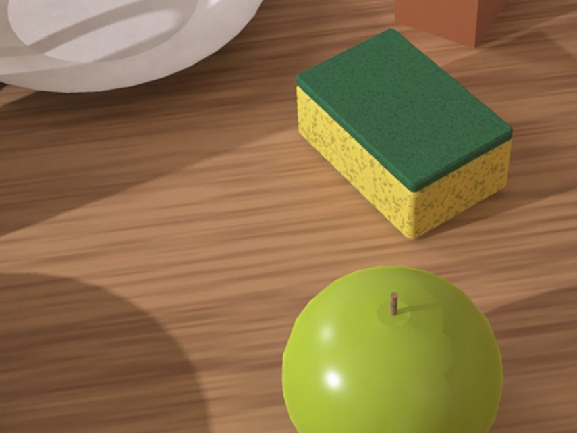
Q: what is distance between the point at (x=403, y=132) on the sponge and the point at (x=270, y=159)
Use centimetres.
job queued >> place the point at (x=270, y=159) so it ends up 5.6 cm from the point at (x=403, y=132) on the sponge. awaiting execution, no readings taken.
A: around 7.5 cm
